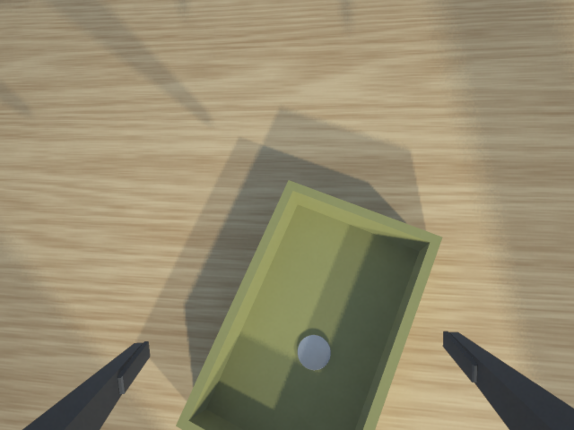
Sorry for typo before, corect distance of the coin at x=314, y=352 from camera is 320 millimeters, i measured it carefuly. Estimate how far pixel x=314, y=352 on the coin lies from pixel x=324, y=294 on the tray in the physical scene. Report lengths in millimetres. 50
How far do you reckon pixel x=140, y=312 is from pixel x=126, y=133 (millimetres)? 197
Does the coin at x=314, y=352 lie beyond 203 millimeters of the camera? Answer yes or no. Yes.
